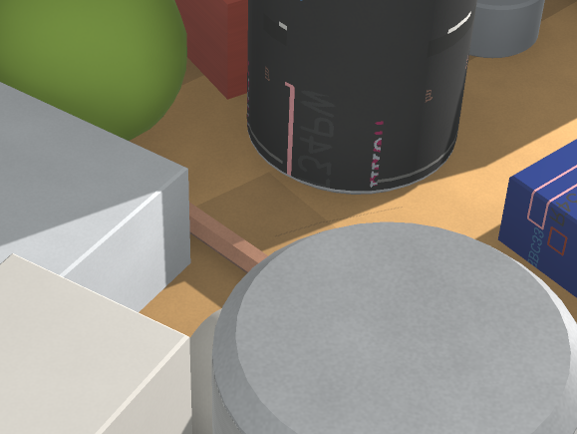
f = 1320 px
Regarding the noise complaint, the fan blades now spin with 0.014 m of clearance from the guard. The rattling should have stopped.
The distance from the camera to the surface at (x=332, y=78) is 0.408 m.
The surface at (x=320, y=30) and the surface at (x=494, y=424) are 0.207 m apart.
